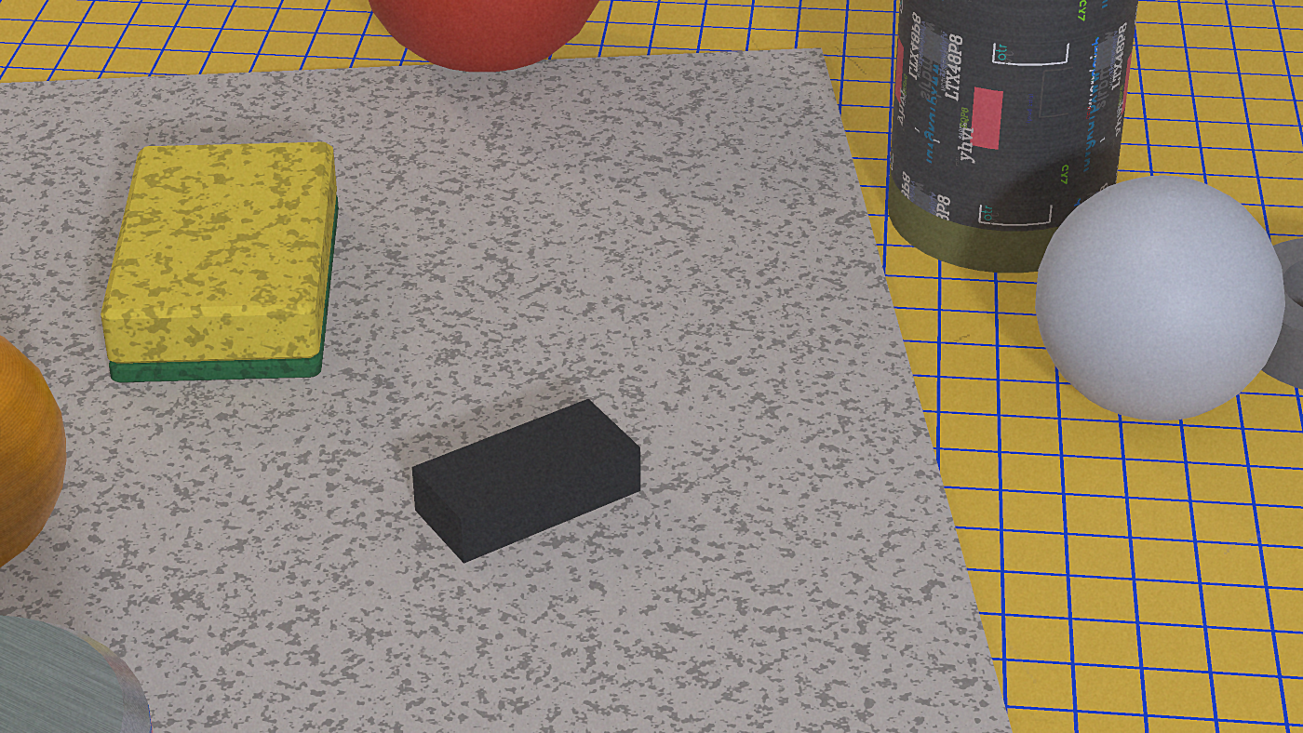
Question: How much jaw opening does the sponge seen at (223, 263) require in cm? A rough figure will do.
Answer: 6

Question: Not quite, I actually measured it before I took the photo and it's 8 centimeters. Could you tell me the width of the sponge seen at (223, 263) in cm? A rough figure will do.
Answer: 8

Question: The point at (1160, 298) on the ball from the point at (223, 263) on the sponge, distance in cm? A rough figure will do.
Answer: 33

